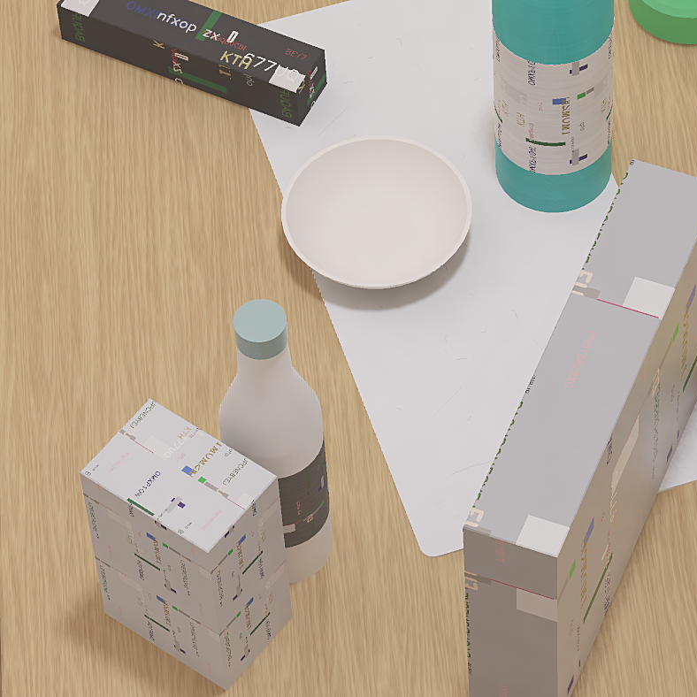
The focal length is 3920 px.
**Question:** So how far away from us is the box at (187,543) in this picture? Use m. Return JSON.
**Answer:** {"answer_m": 2.22}

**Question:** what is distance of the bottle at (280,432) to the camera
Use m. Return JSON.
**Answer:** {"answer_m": 2.26}

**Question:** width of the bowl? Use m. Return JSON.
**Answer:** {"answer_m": 0.12}

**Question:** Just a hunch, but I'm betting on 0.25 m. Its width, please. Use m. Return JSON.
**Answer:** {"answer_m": 0.12}

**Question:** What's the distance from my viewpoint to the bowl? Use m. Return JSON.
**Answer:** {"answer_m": 2.54}

